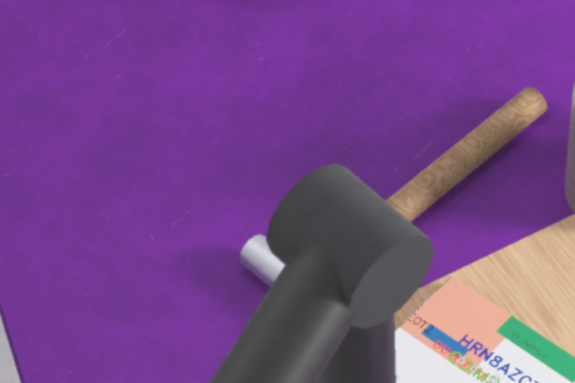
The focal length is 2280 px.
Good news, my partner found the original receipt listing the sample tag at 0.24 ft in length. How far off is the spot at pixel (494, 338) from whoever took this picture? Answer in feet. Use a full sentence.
The range from the camera to the spot at pixel (494, 338) is 5.5 ft.
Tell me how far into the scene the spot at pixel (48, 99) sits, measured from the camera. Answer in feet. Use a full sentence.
The distance from the camera to the spot at pixel (48, 99) is 6.1 ft.
